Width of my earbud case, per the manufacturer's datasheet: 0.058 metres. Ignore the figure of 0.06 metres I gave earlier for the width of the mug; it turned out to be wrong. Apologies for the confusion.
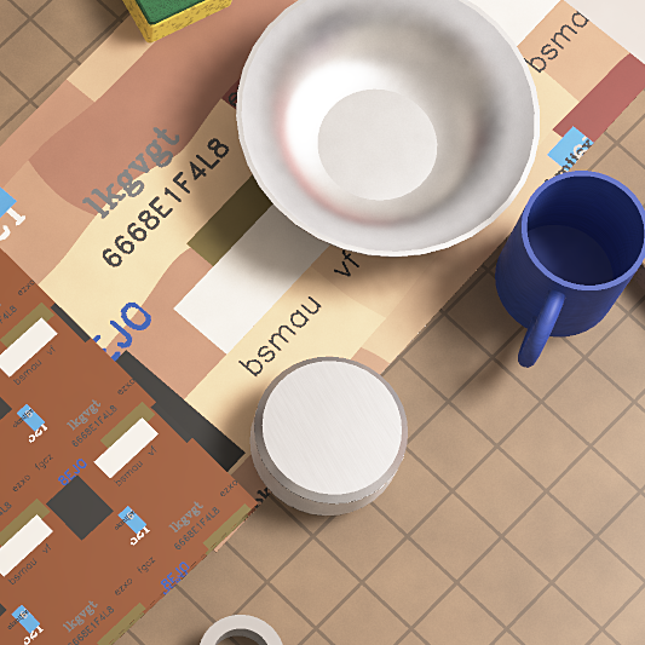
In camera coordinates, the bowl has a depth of 1.49 metres.
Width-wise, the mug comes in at 0.07 metres.
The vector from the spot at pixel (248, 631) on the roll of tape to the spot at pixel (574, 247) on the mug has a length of 0.3 metres.
